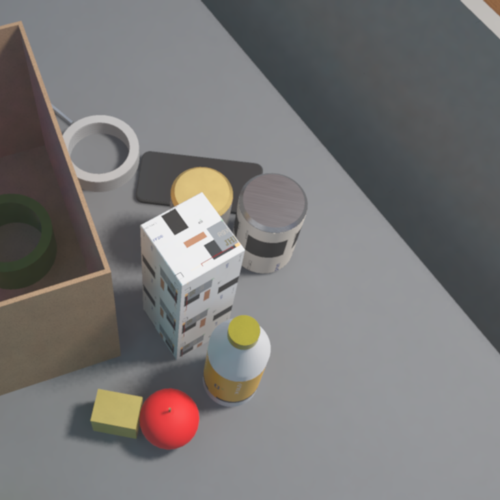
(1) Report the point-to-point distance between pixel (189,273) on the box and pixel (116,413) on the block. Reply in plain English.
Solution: About 19.5 centimeters, straight-line.
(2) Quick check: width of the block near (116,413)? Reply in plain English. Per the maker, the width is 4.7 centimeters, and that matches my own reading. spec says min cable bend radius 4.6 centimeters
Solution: It's 4.7 centimeters, as stated.
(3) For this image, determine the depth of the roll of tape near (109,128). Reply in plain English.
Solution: The camera is 99.5 centimeters from the roll of tape near (109,128).
